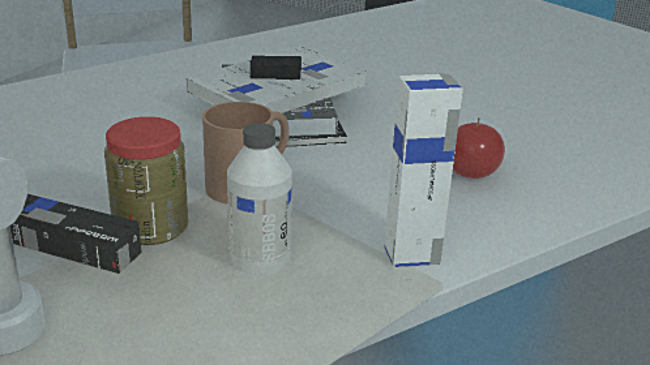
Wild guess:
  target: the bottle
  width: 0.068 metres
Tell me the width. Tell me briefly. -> Somewhere near 0.059 metres.
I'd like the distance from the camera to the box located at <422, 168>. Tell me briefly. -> Looks like 0.766 metres.
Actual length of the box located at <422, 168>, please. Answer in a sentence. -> It's 0.189 metres long.
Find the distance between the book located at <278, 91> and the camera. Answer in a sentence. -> I'd say 1.079 metres.
